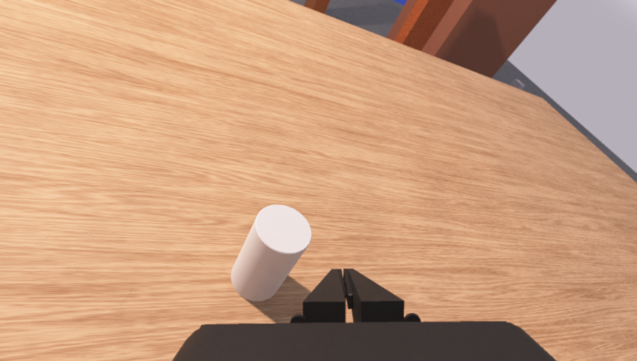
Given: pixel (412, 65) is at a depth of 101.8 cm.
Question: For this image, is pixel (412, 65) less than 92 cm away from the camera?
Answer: No

